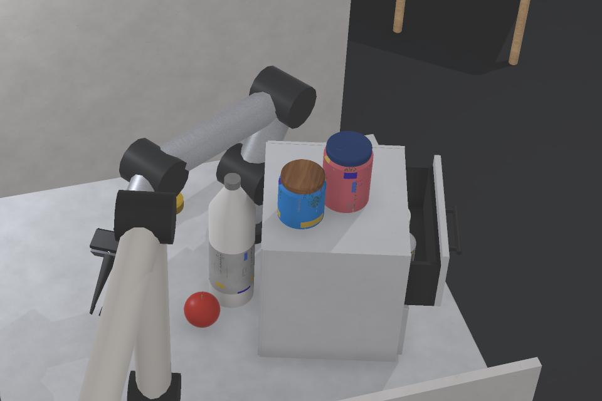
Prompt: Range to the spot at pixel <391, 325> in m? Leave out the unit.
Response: 2.48

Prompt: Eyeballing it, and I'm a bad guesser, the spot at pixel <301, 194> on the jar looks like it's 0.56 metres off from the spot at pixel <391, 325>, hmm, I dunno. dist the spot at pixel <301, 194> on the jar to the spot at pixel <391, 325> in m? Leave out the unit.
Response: 0.34

